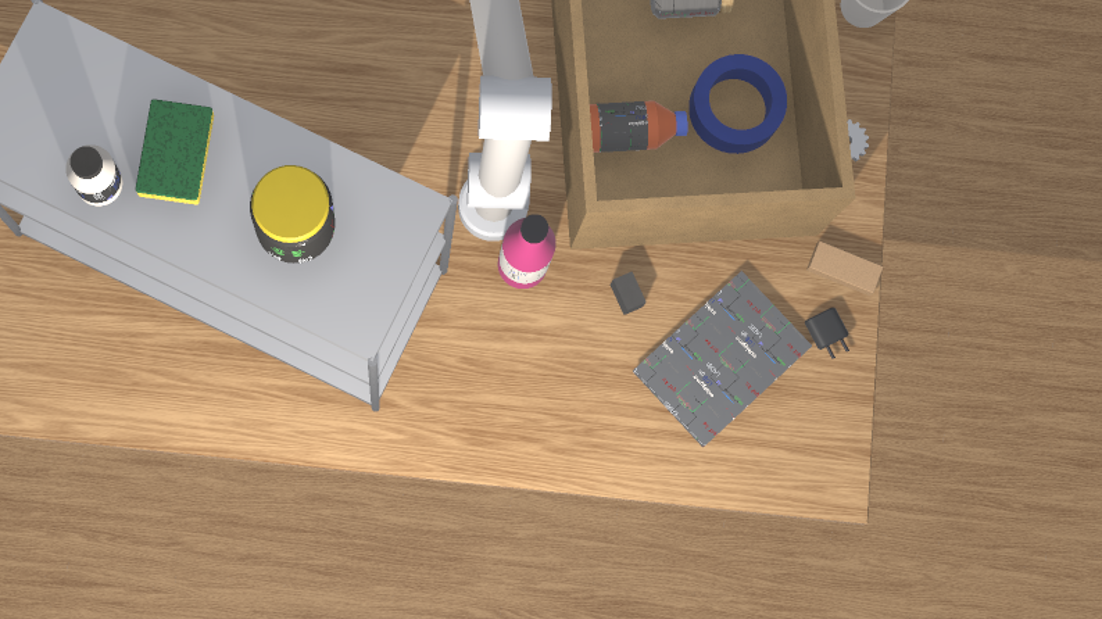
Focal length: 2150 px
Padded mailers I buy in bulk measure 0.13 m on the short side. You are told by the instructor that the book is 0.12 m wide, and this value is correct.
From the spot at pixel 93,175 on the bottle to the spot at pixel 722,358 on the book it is 0.86 m.
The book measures 0.12 m across.
